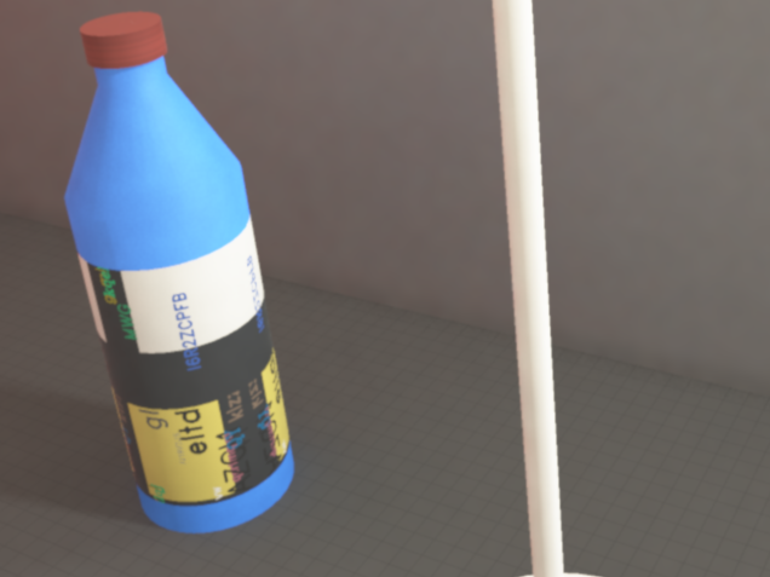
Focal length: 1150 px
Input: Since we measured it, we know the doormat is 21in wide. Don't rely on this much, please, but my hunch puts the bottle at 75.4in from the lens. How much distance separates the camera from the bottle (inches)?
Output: 17.7in
